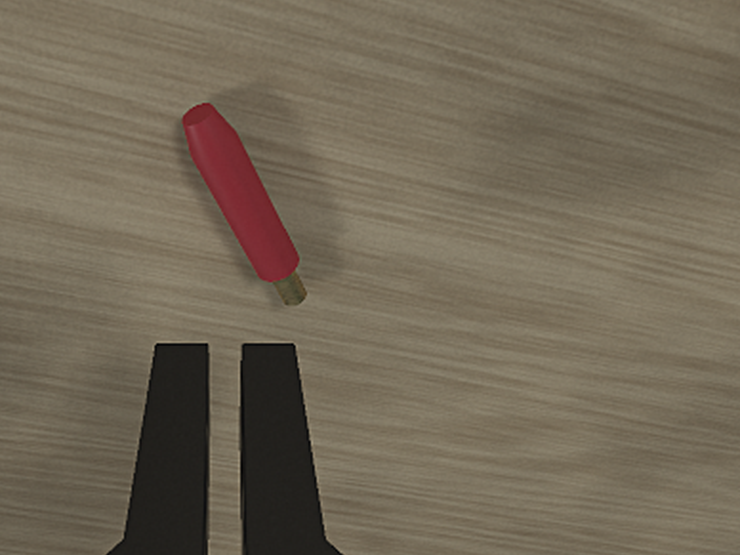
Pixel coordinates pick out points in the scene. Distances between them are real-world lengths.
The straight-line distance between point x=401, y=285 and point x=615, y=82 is 5.9 cm.
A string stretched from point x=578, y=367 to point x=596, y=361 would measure 0.4 cm.
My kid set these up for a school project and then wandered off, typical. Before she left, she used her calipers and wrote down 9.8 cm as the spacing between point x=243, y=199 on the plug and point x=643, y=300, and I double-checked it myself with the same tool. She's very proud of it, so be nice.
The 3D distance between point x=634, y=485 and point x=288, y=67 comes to 17 cm.
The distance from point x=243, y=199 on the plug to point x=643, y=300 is 9.8 cm.
